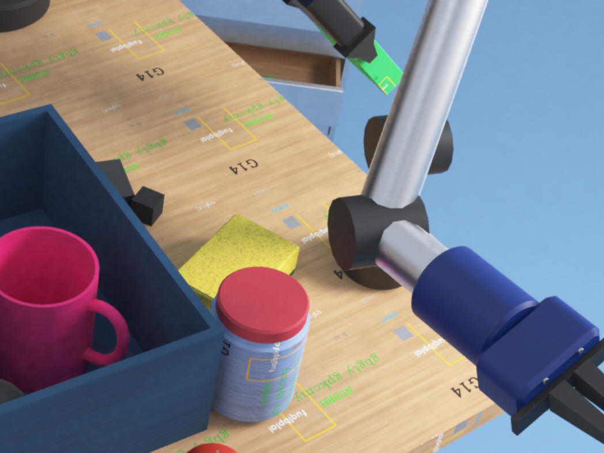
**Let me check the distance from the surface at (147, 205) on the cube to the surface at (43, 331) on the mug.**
239 mm

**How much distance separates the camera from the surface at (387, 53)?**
3237 mm

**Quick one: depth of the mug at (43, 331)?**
1184 mm

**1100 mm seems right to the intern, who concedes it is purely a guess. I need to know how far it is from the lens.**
1184 mm

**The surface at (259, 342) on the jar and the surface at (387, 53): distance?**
2118 mm

